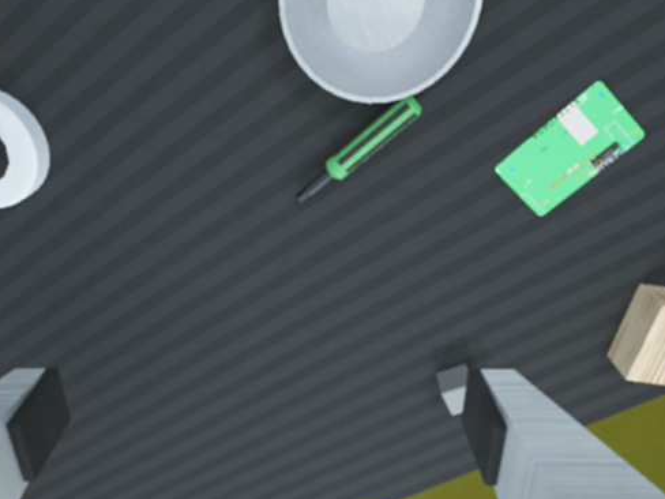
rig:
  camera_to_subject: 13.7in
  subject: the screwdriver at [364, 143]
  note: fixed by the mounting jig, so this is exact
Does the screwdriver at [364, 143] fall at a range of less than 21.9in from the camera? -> yep
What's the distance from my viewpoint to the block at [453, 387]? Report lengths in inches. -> 17.1in.
